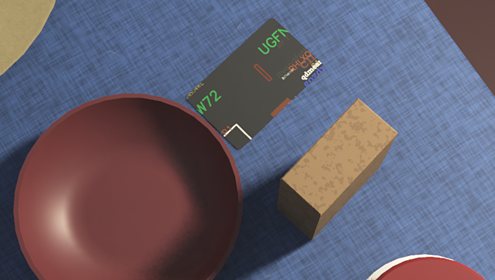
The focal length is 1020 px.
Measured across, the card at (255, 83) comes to 5.3 cm.
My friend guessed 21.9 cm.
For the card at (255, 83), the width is 5.3 cm.
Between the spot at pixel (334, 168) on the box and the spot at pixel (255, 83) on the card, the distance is 13.4 cm.
